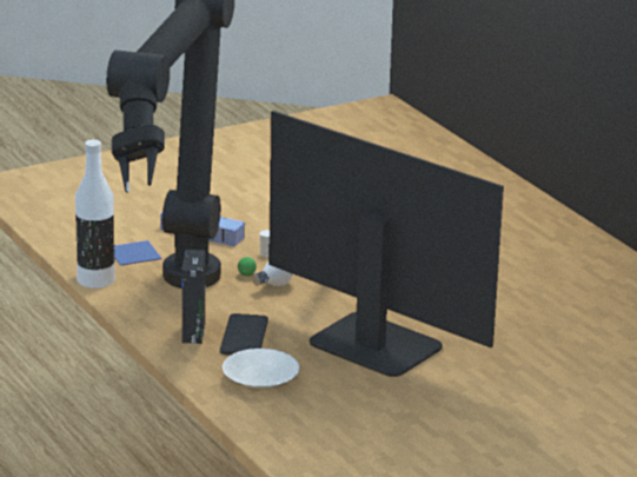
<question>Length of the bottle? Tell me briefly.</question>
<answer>0.31 meters or so.</answer>
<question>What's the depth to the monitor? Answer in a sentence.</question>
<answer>It's 4.2 meters away.</answer>
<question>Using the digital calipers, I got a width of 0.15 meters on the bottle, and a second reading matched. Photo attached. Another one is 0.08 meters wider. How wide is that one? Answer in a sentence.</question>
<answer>That comes to 0.23 meters.</answer>
